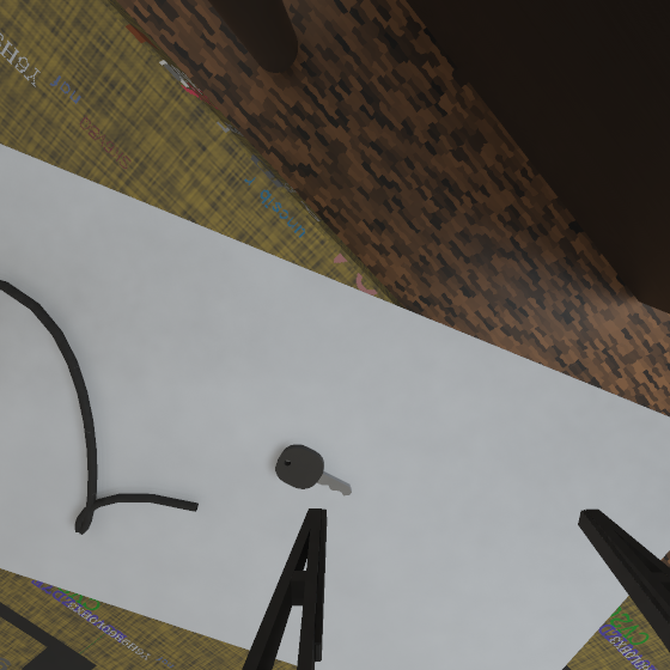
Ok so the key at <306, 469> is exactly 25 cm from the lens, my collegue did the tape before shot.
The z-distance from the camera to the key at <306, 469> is 25 cm.
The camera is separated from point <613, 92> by 49 cm.
